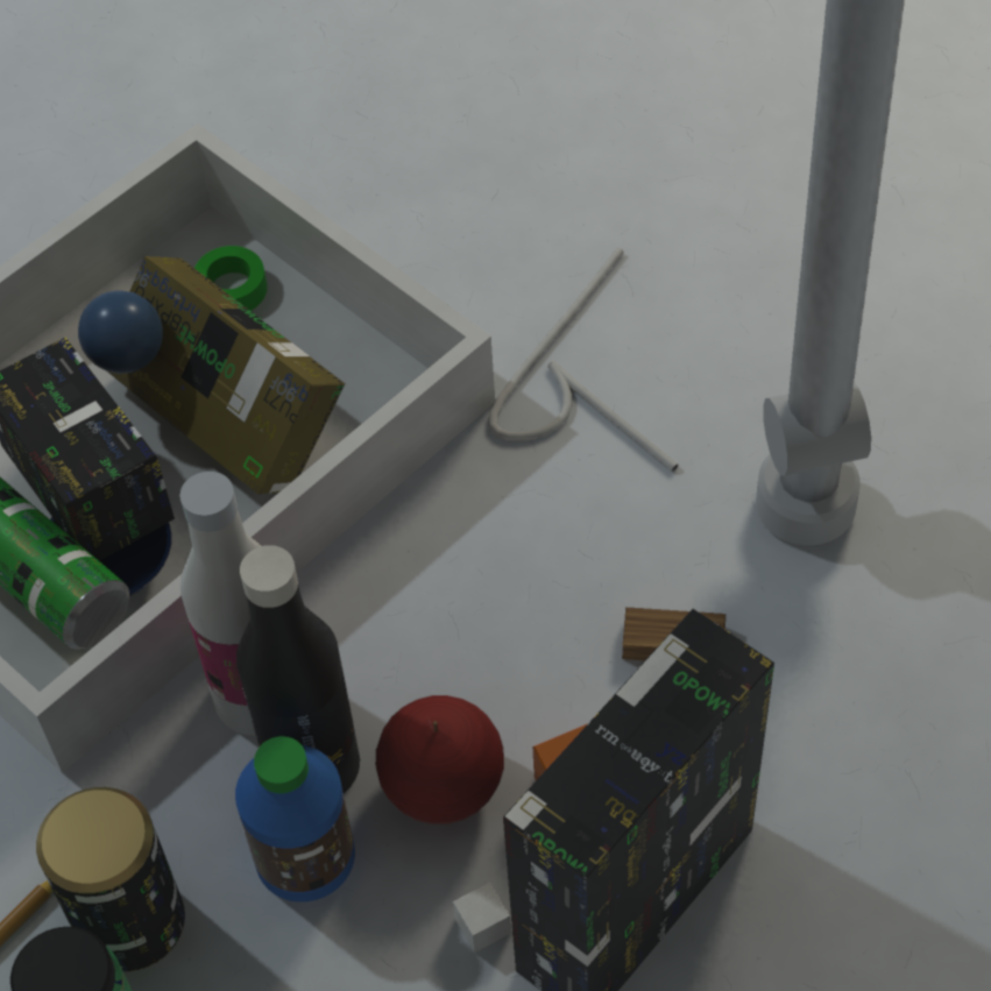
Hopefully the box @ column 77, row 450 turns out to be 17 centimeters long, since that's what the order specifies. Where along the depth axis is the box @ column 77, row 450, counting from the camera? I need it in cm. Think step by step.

Real size ≈ 14.4 cm
Endpoints: (15, 362), (140, 537)
Size in pixels = sqrt((140 - 15)^2 + (537 - 362)^2) = 215 px
Focal length ≈ 2160 px
Depth = focal length * real size / size in pixels = 2160 * 14.4 / 215 = 144.7 cm
